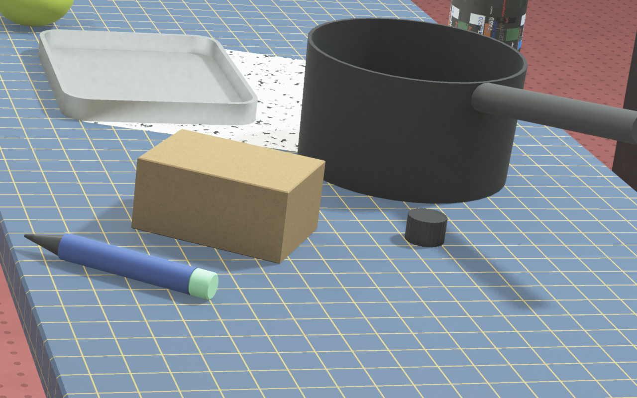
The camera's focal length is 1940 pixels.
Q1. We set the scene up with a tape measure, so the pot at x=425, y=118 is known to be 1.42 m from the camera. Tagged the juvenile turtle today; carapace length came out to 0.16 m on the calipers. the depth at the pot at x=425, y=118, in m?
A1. 1.42 m.

